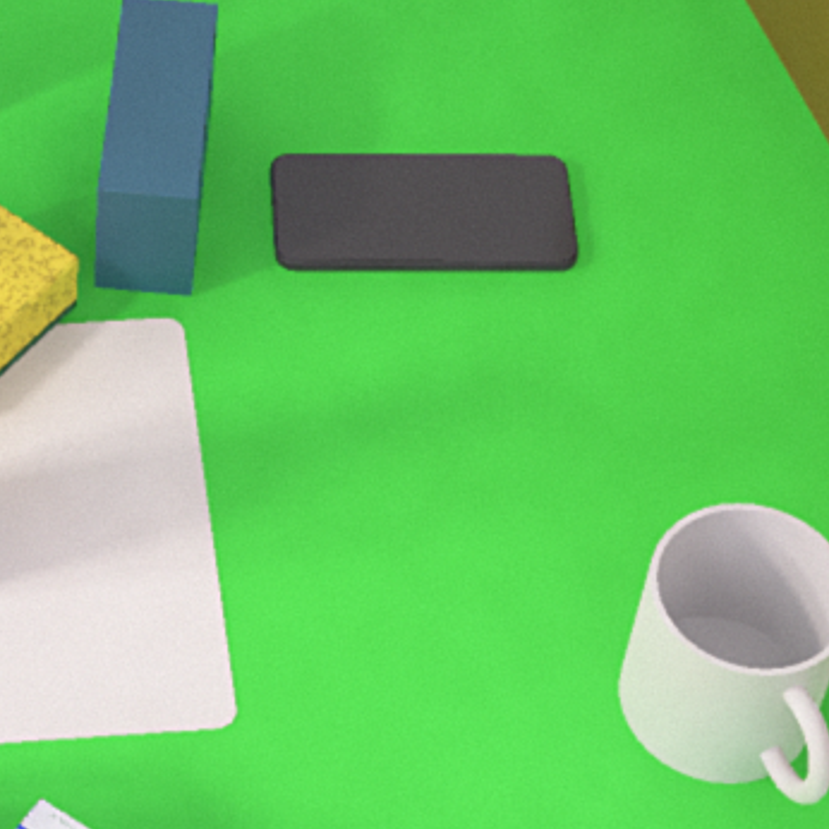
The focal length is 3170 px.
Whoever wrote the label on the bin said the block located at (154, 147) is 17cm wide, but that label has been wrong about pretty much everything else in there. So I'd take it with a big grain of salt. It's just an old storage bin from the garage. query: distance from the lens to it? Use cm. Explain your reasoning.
Actual size ≈ 4.9 cm
Endpoints: (105, 140), (205, 150)
Apparent size = sqrt((205 - 105)^2 + (150 - 140)^2) = 100 px
Depth = focal length * actual size / apparent size = 3170 * 4.9 / 100 = 155.3 cm
